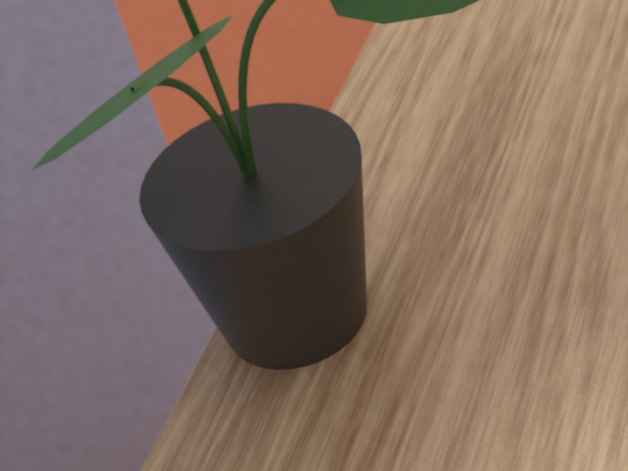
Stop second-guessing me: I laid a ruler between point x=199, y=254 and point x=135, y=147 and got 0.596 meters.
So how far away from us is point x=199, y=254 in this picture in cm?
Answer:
69.6 cm
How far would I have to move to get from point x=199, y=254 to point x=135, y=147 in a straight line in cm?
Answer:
59.6 cm
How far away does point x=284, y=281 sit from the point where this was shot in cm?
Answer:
71 cm
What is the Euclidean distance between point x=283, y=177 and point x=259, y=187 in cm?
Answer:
1.5 cm
